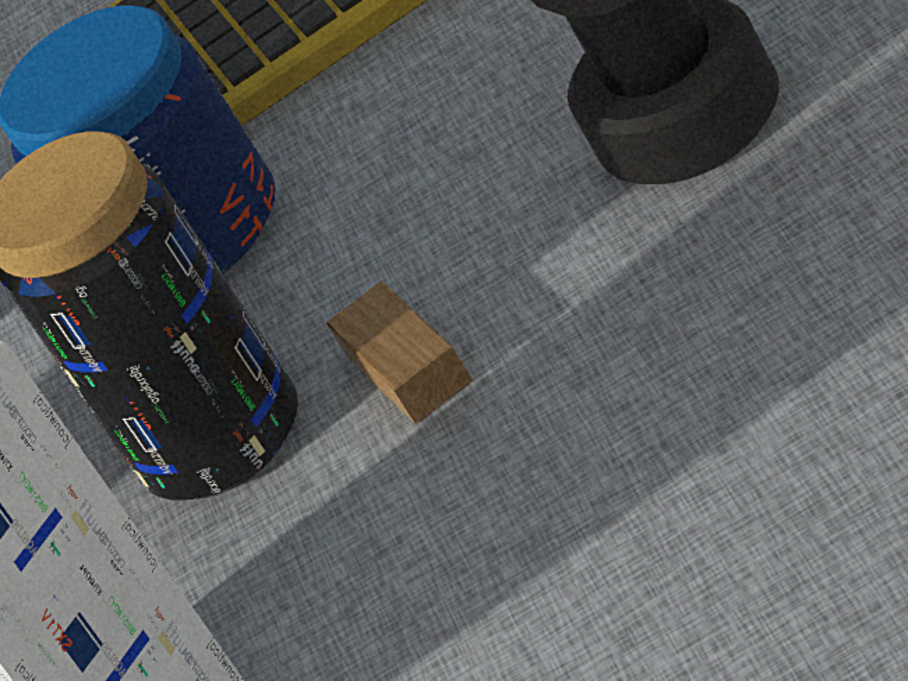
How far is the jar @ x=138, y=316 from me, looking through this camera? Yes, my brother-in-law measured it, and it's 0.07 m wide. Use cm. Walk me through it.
True size ~ 7.0 cm (given)
Opposite edges: (62, 368), (216, 265)
Apparent size = sqrt((216 - 62)**2 + (368 - 265)**2) = 185 px
Focal length ~ 3820 px
Distance = focal length * true size / apparent size = 3820 * 7.0 / 185 = 144.5 cm
